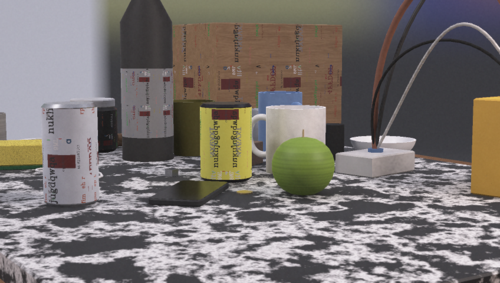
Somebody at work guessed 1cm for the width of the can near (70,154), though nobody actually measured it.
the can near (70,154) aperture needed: 6cm
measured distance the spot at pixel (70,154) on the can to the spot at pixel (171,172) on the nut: 26cm
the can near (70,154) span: 12cm
